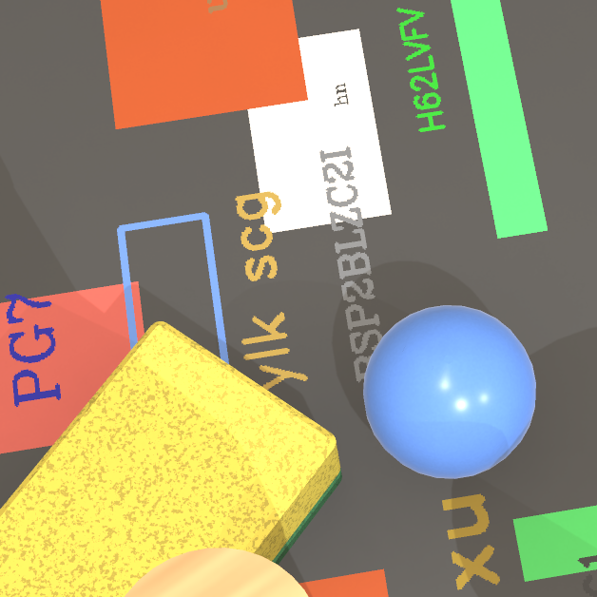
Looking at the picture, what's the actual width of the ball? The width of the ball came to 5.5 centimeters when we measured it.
5.5 centimeters

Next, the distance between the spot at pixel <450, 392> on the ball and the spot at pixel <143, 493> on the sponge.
roughly 10.2 centimeters

